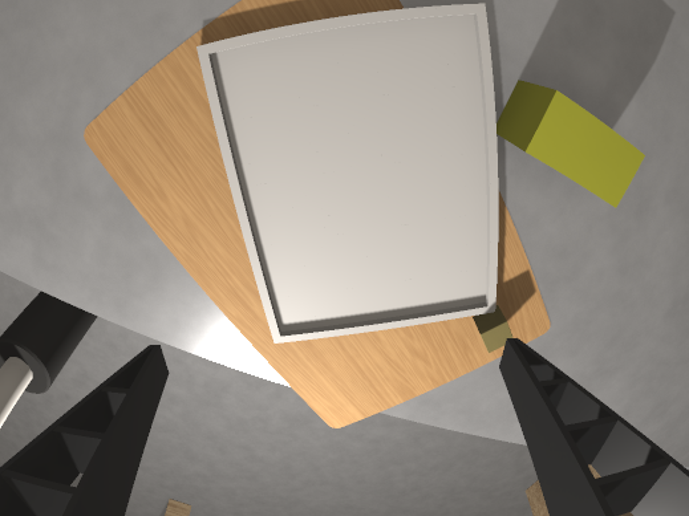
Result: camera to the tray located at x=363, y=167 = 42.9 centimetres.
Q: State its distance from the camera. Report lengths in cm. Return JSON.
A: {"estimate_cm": 42.9}
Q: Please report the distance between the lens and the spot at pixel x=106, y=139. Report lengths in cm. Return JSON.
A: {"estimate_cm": 40.4}
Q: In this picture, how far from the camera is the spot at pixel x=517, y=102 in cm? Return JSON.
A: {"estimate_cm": 38.2}
